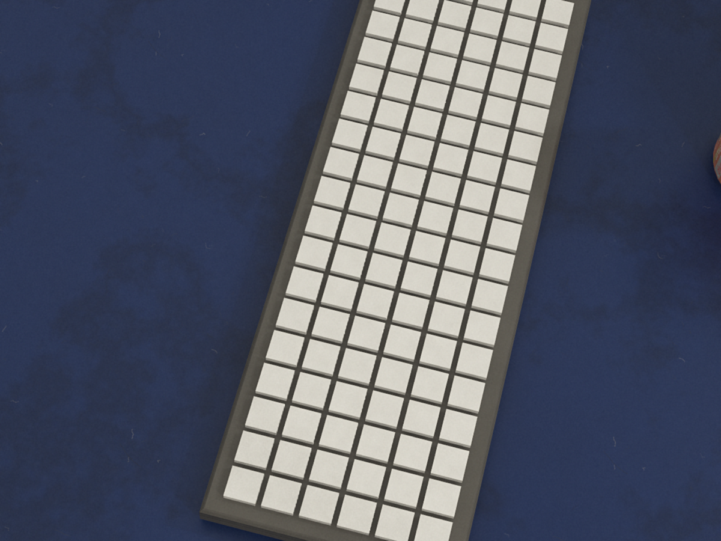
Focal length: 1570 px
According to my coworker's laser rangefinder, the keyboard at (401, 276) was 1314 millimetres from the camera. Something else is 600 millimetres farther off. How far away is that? It works out to 1914 millimetres.
